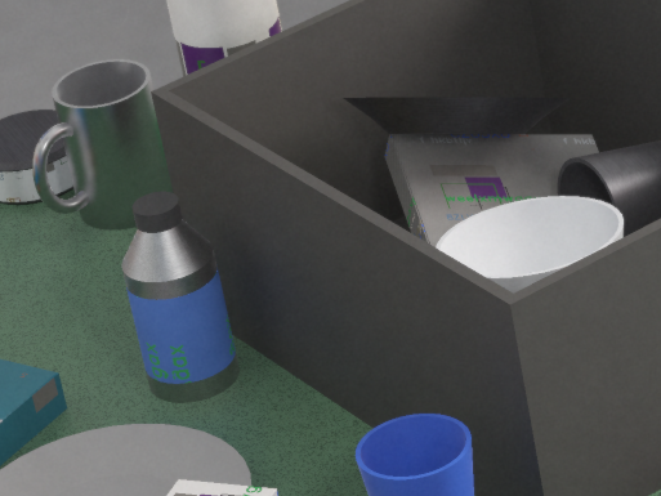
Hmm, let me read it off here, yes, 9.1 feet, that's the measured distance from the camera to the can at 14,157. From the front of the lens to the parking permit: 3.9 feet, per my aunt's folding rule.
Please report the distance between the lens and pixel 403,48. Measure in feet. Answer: 8.6
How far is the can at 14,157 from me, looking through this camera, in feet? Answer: 9.1
